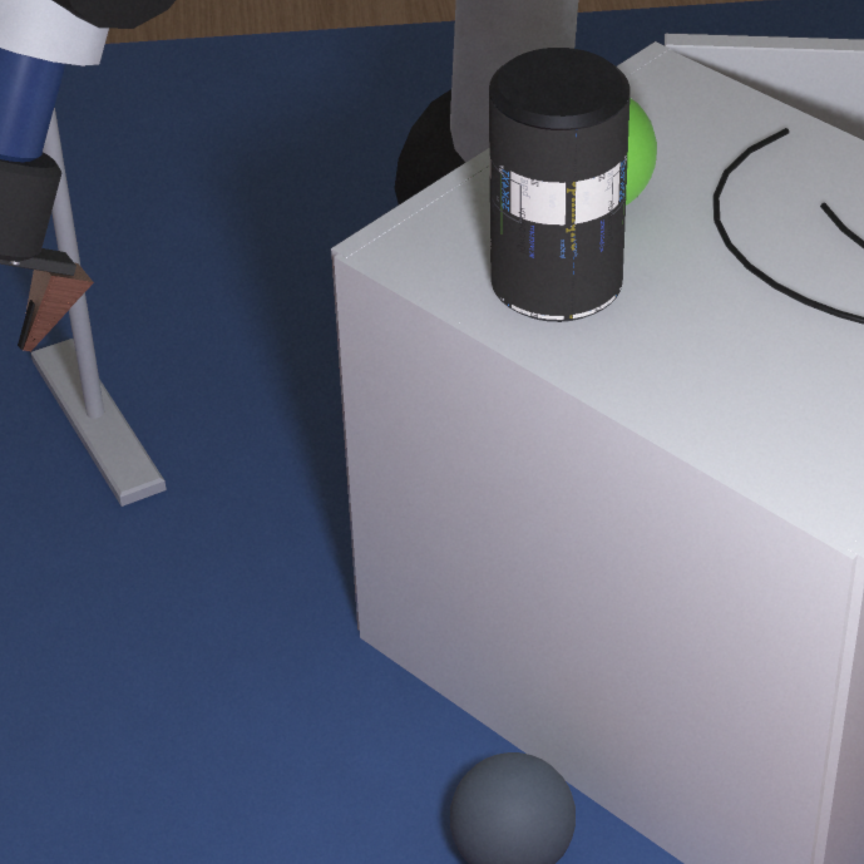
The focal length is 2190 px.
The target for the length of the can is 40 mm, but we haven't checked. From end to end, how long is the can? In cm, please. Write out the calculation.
Distance ≈ 105.0 cm
Endpoints: (559, 48), (559, 321)
Span in pixels = 321 − 48 = 273 px
Real span = distance × span in pixels / focal length = 105.0 × 273 / 2190 = 13.1 cm
